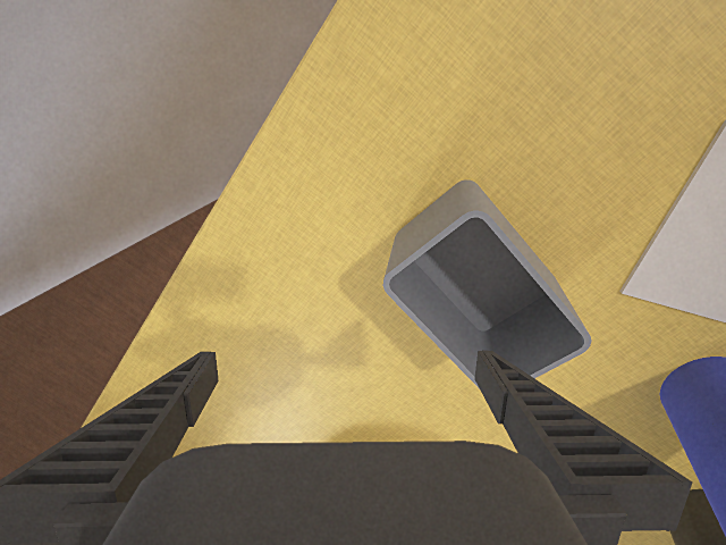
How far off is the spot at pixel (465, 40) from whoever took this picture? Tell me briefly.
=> Close to 0.215 m.
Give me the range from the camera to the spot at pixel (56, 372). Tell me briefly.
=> Close to 1.741 m.
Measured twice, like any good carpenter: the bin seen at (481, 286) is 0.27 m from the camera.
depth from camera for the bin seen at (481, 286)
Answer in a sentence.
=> That's 0.27 m.
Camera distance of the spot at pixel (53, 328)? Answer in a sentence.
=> The camera is 1.616 m from the spot at pixel (53, 328).
